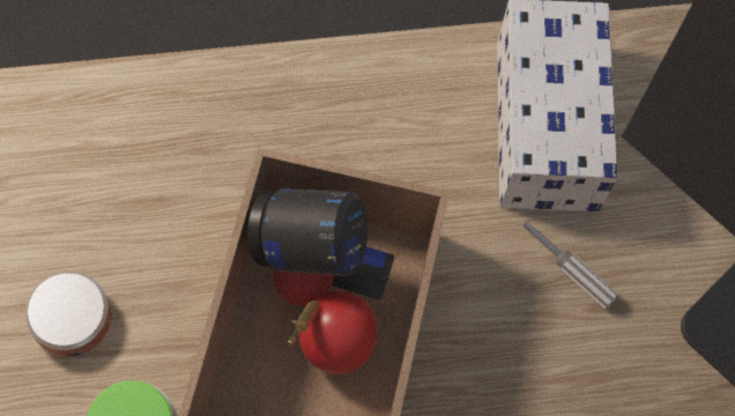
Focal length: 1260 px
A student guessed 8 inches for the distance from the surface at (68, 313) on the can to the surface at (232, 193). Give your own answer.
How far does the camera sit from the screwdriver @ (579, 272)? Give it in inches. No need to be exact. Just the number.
53
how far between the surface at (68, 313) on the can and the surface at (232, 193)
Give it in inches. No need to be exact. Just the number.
9
